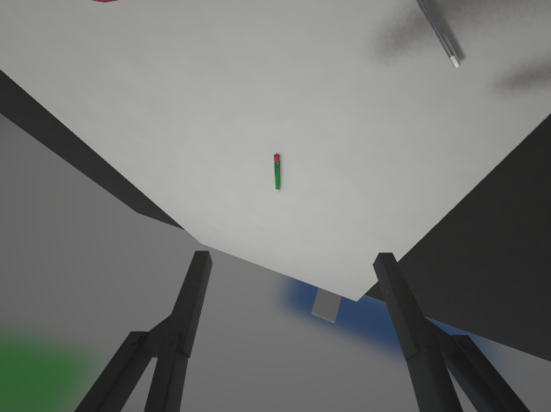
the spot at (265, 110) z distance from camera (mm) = 283
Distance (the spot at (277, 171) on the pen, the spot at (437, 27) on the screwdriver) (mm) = 250
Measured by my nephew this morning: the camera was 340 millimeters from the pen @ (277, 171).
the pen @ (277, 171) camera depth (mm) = 340
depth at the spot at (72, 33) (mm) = 270
